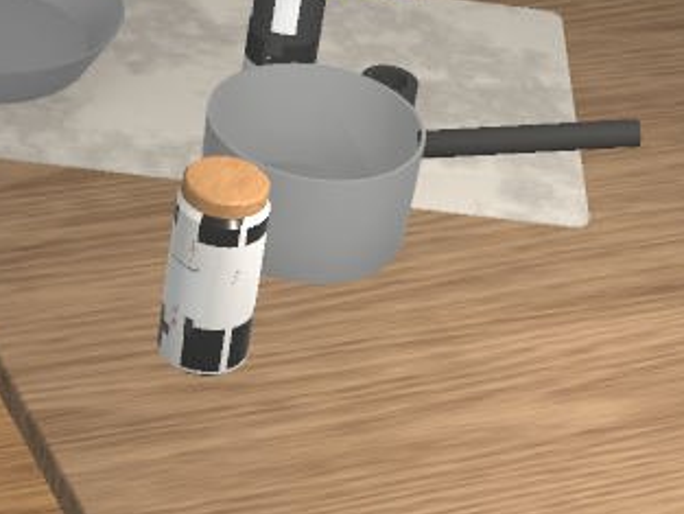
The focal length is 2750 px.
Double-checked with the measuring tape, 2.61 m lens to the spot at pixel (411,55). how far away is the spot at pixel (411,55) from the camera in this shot 2.61 m
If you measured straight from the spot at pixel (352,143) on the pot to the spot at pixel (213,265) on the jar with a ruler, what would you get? 0.34 m
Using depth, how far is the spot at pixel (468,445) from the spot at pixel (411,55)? 0.58 m
